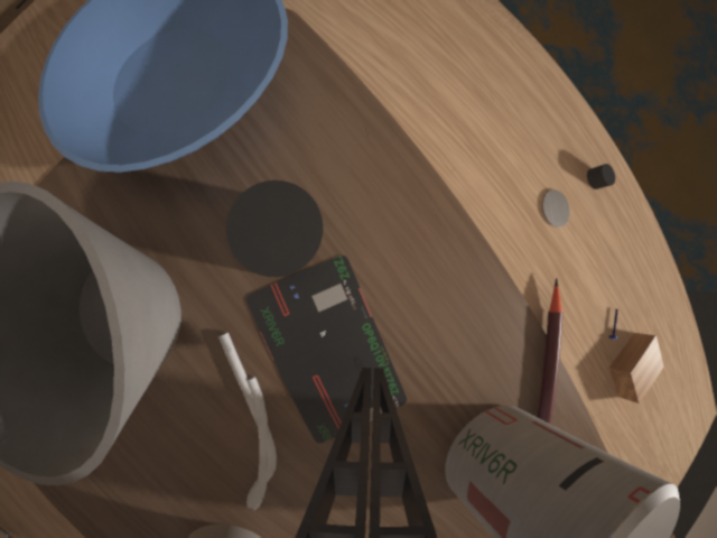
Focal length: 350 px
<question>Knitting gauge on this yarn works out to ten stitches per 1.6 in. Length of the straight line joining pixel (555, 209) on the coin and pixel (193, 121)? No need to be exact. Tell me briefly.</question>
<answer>A string stretched from pixel (555, 209) on the coin to pixel (193, 121) would measure 9 in.</answer>
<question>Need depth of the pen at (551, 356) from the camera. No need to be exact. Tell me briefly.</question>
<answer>The camera is separated from the pen at (551, 356) by 8 in.</answer>
